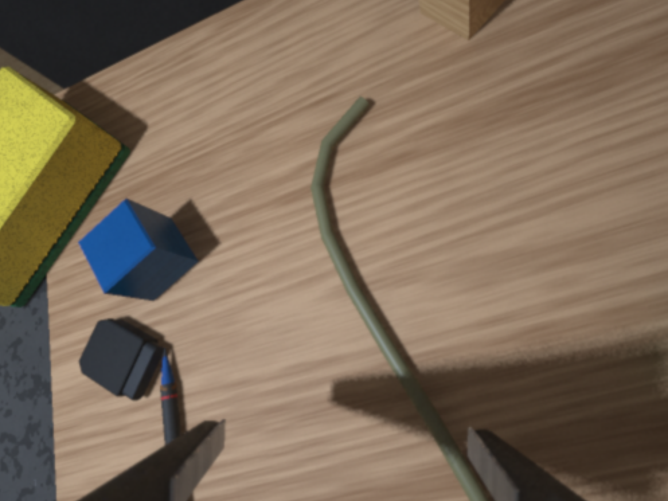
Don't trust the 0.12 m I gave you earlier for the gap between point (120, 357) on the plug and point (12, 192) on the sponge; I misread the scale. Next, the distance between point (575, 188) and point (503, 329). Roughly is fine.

0.07 m.

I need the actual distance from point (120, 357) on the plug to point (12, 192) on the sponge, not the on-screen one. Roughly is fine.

0.1 m.

